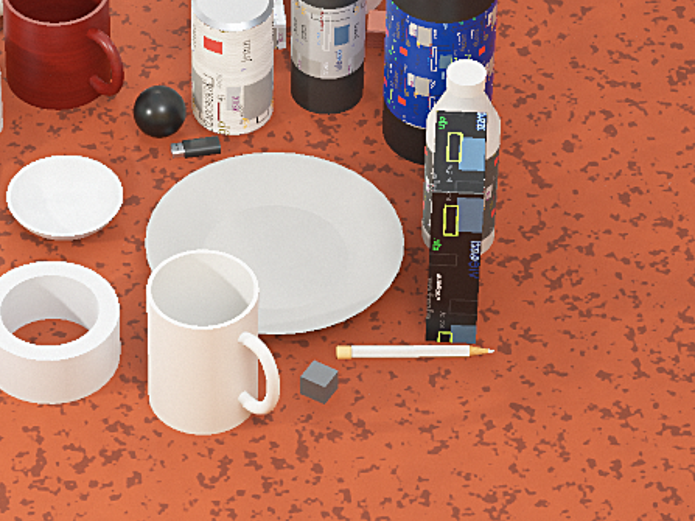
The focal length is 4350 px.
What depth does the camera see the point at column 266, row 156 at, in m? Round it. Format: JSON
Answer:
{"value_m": 3.5}
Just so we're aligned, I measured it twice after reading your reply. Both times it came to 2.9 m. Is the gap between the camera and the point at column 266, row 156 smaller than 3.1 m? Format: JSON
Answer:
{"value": true}
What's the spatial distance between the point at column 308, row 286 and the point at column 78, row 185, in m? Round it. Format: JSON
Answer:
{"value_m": 0.2}
